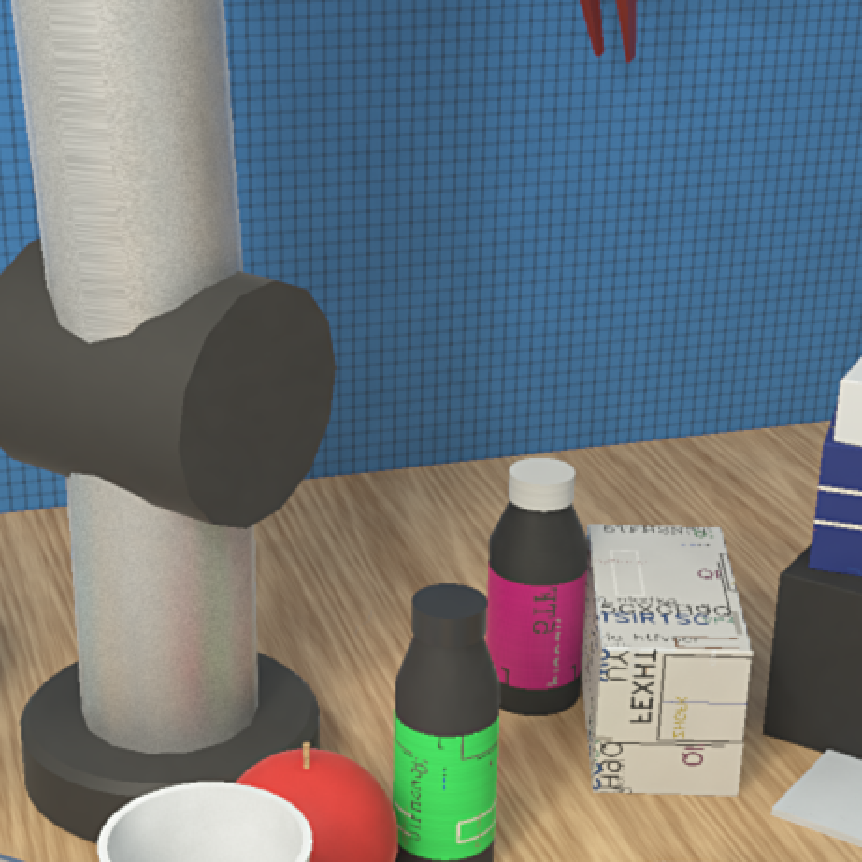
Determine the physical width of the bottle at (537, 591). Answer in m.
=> Somewhere near 0.04 m.
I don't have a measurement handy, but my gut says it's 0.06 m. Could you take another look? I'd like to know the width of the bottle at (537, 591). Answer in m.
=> My estimate is 0.04 m.
